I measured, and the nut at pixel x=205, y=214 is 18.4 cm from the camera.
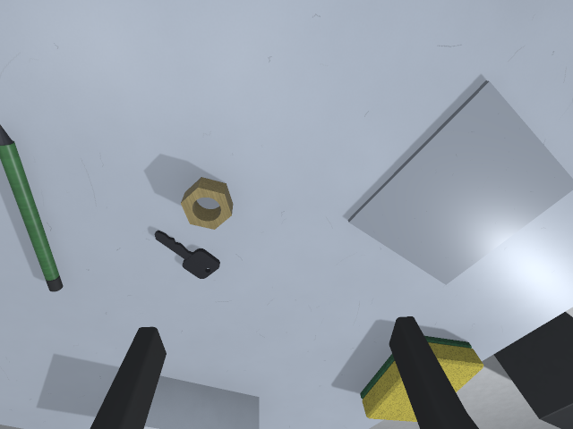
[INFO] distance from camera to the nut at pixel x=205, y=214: 18.4 cm.
